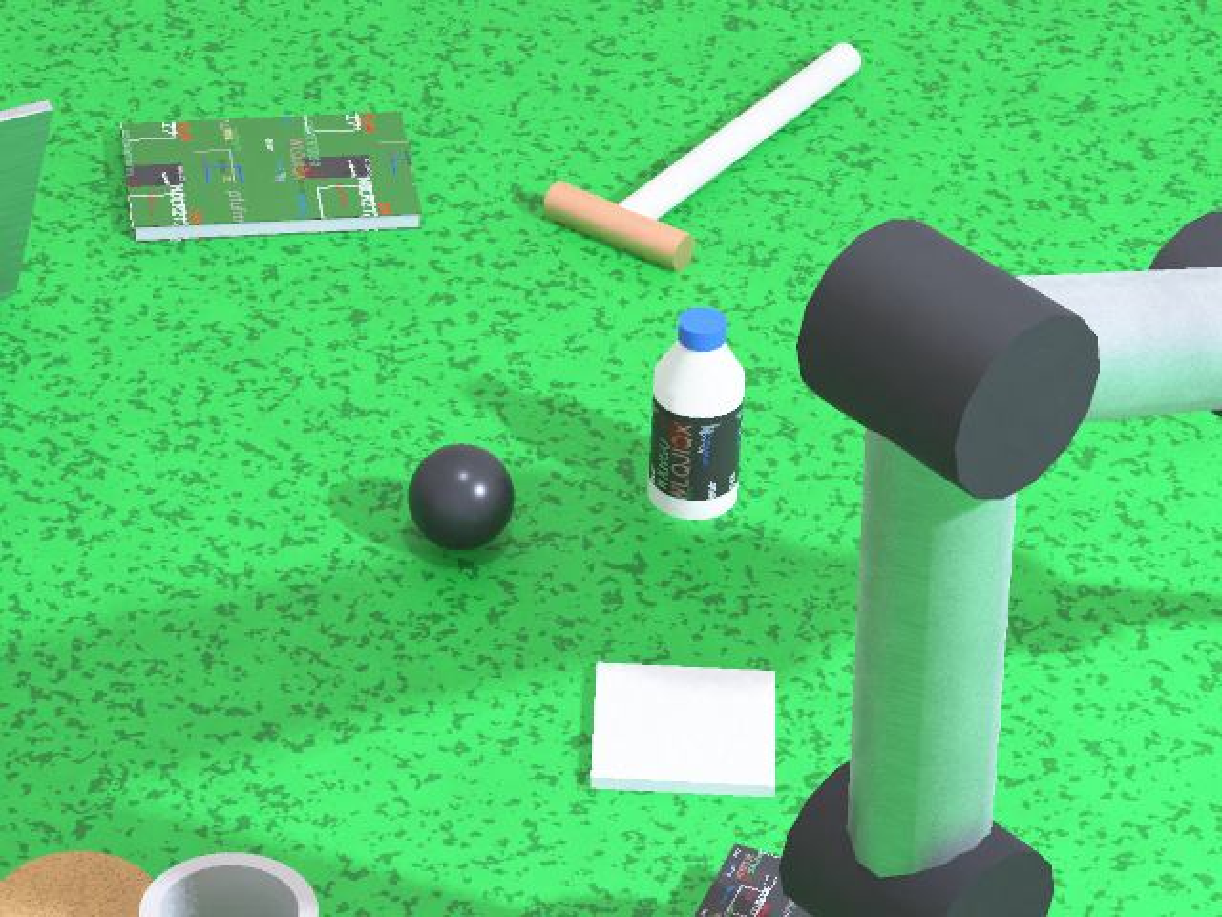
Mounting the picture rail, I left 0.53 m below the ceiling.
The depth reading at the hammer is 3.01 m.
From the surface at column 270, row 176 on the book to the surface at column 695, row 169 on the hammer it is 0.3 m.
